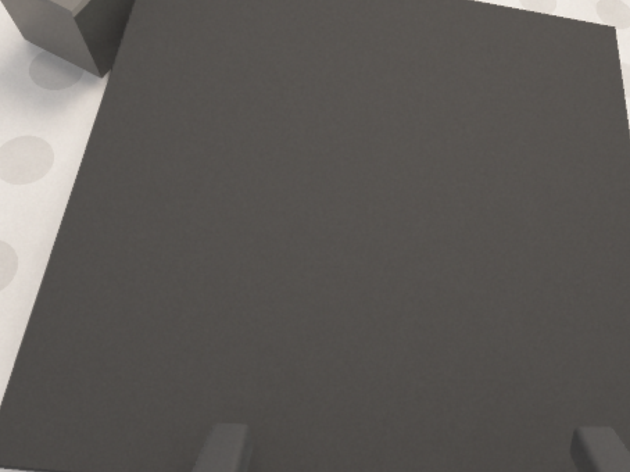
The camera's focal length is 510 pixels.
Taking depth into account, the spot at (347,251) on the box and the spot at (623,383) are 8.9 centimetres apart.
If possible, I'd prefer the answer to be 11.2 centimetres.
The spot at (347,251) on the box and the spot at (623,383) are 8.9 centimetres apart.
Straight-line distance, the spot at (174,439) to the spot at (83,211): 6.8 centimetres.
